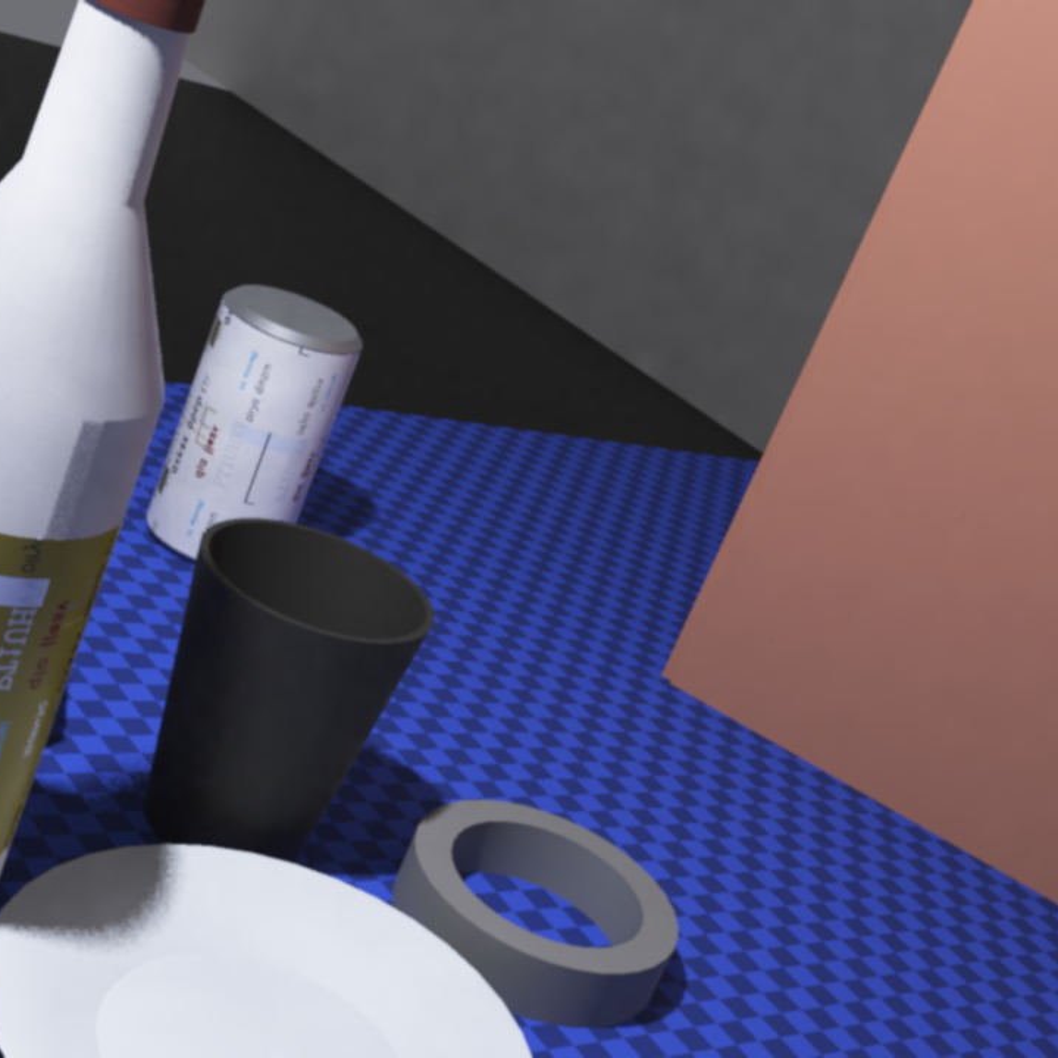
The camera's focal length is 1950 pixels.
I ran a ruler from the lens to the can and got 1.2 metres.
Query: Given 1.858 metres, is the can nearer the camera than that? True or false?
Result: True.
